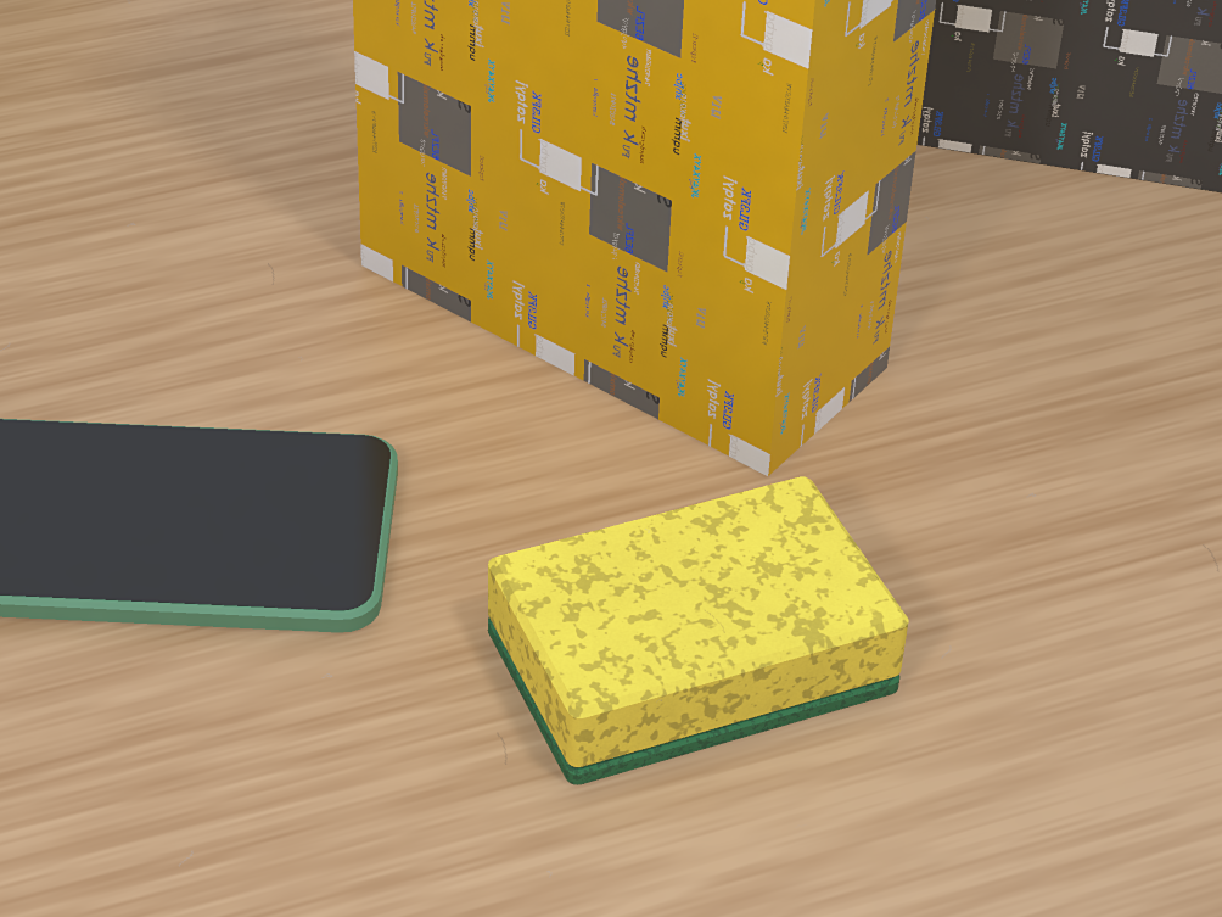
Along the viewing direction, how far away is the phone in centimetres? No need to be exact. Roughly 77 centimeters
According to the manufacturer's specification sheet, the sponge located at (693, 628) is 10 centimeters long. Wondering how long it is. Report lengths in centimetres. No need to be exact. 10 centimeters
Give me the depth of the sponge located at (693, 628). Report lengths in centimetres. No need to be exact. Roughly 70 centimeters
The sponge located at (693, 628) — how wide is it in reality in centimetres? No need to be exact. Roughly 7 centimeters
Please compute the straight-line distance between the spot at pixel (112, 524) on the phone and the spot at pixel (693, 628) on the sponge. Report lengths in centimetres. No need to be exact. Roughly 17 centimeters
